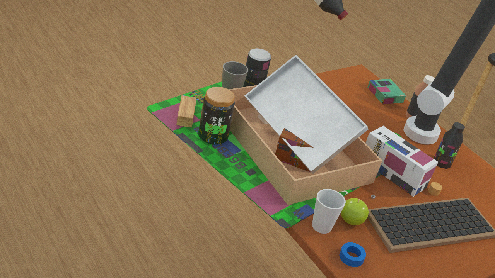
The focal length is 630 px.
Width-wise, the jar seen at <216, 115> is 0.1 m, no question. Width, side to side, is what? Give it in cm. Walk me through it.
True size ≈ 10.0 cm (given)
No estimate is needed, so the answer is 10.0 cm.
